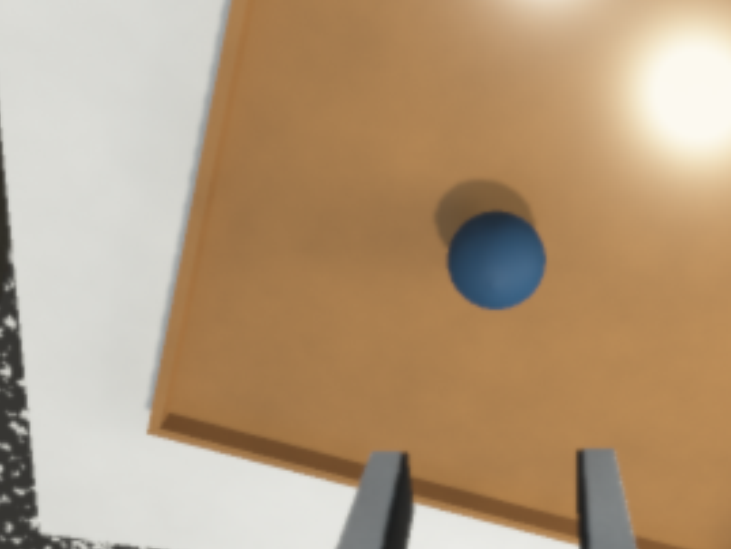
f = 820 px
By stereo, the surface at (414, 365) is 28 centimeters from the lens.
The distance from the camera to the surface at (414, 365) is 28 centimeters.
